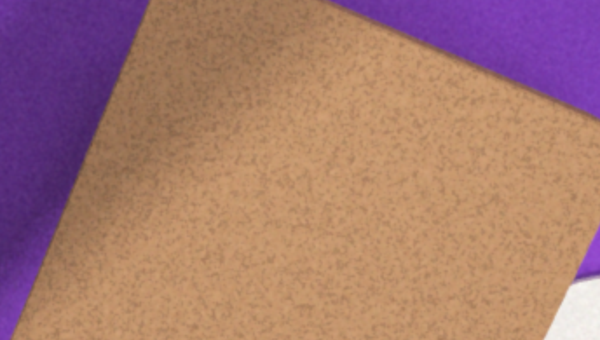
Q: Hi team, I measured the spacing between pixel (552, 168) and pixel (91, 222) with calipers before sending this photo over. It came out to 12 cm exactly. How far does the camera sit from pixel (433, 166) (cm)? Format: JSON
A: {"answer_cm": 25.6}
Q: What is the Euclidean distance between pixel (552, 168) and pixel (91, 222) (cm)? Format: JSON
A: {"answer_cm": 12}
